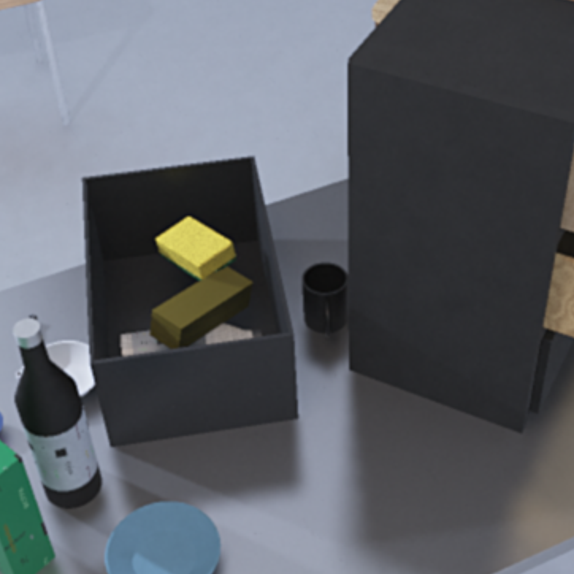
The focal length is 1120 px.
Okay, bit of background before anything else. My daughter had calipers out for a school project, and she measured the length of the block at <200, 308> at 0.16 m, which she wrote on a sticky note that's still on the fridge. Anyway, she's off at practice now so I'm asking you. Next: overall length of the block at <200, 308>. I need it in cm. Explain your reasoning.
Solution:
Real size ≈ 16.0 cm (your figure)
No estimate is needed, so the answer is 16.0 cm.
